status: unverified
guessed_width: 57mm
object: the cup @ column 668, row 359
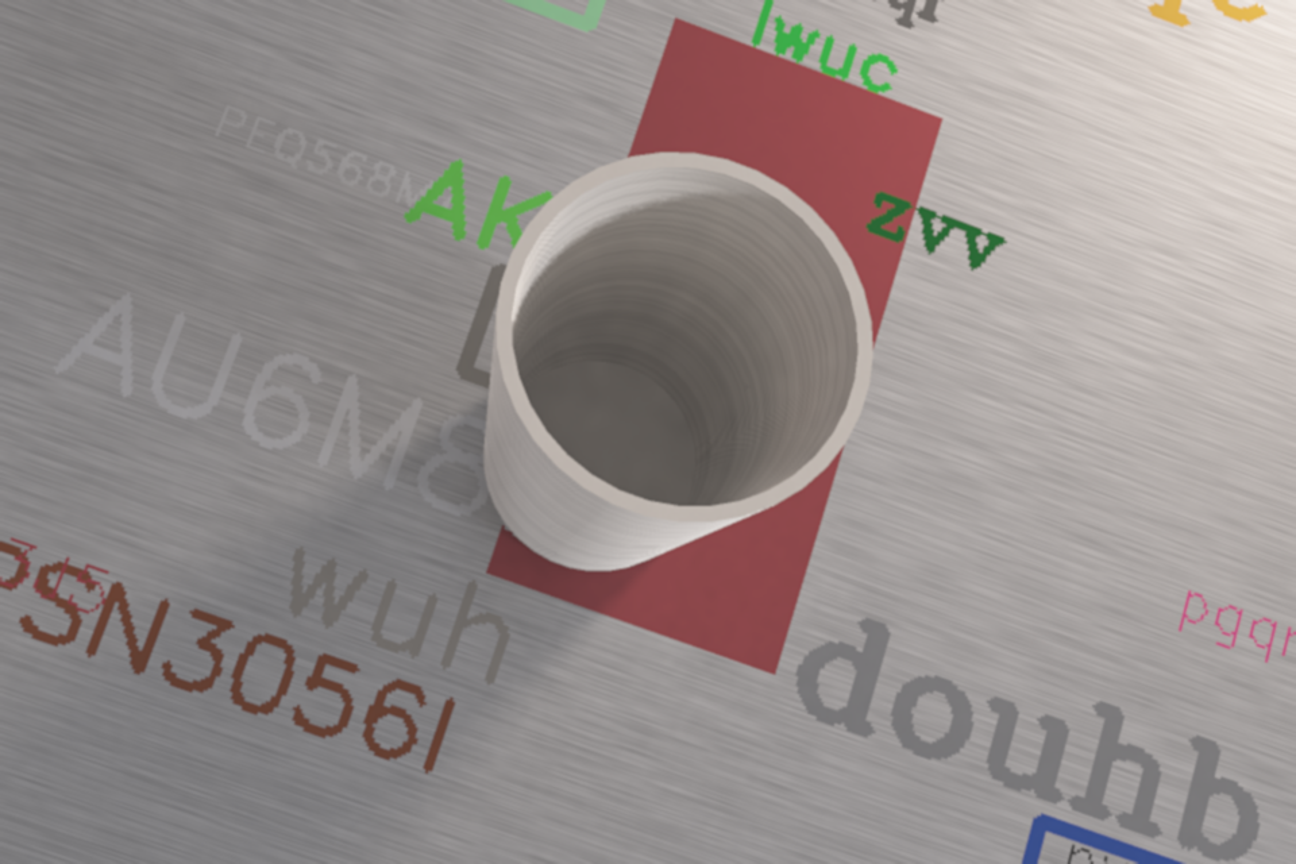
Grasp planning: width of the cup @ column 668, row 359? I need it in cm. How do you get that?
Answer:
Distance from the camera ≈ 50.5 cm
Edges: (486, 422), (852, 265)
Apparent span = √((852 − 486)² + (422 − 265)²) = 398 px
Focal length ≈ 2550 px
Physical span = distance from the camera × apparent span ÷ focal length = 50.5 × 398 ÷ 2550 = 7.9 cm
